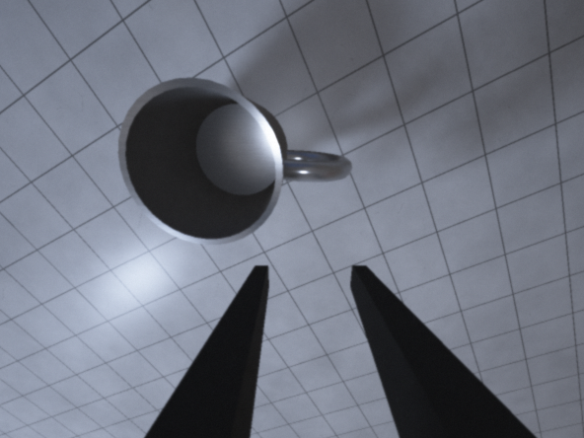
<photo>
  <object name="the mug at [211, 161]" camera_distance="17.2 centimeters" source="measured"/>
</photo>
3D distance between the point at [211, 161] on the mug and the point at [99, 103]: 8.4 centimeters
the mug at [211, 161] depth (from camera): 17.2 centimeters
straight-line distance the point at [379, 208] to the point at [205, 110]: 14.1 centimeters
